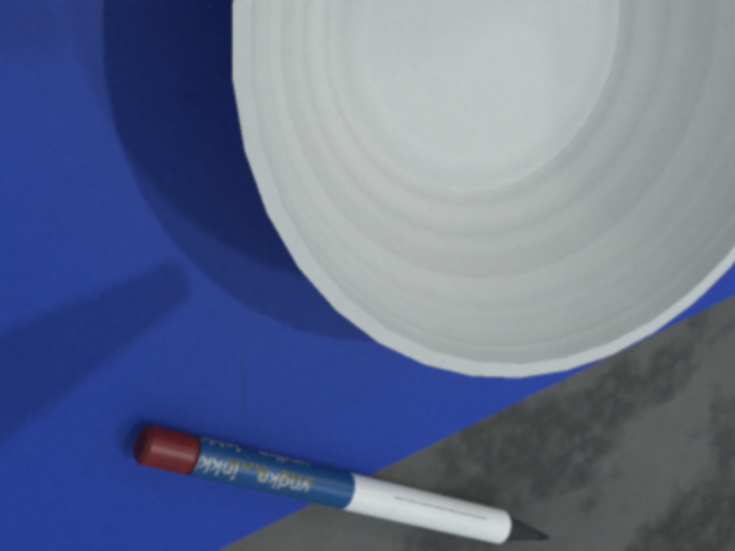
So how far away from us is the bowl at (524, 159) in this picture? Estimated at 22.1 cm.
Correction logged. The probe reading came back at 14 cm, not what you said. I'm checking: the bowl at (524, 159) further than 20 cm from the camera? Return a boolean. False
